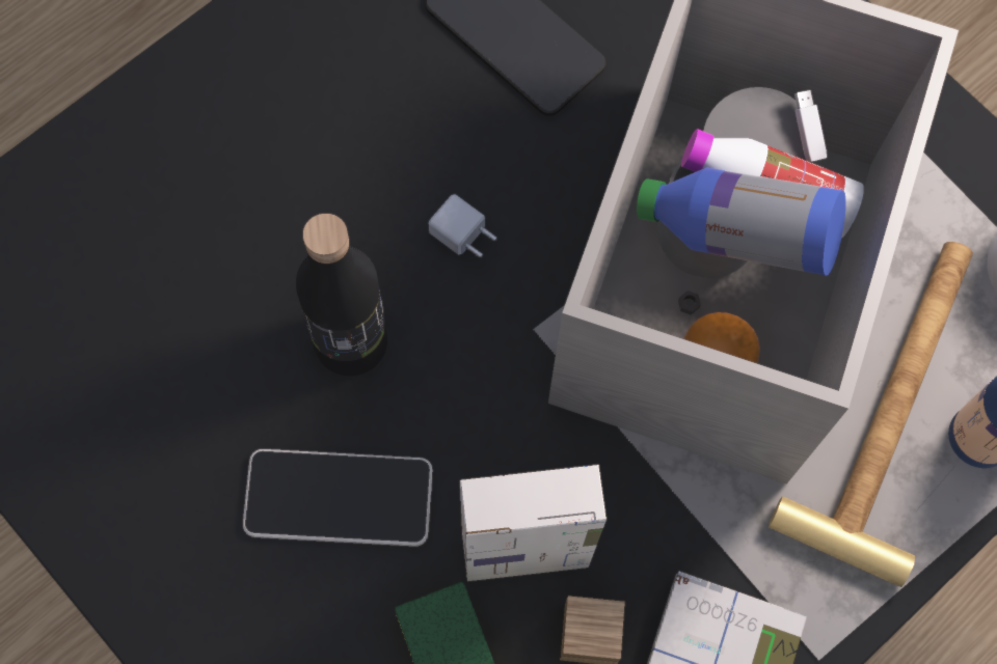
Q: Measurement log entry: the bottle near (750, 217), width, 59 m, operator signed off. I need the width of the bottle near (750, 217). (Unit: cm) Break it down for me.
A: 59 m can't be right, so I'll go by the picture.
Depth ≈ 112.1 cm
Endpoints: (732, 257), (747, 174)
Span in pixels = √((747 − 732)² + (257 − 174)²) = 84 px
Focal length ≈ 1580 px
Real span = depth × span in pixels ÷ focal length = 112.1 × 84 ÷ 1580 = 6.0 cm
